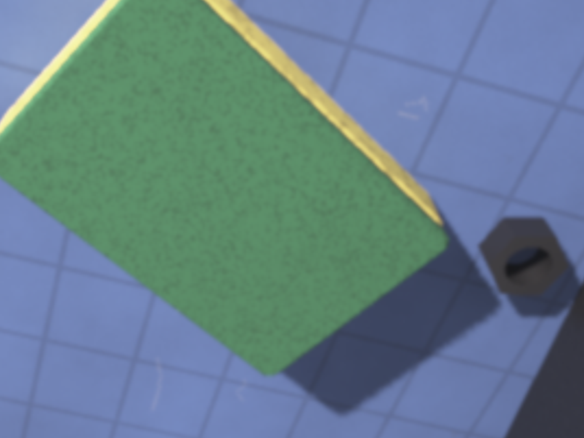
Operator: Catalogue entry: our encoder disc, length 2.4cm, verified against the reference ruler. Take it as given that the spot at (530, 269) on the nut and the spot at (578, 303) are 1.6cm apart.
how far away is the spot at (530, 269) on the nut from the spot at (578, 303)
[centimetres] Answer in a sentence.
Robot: It comes to 1.6cm.
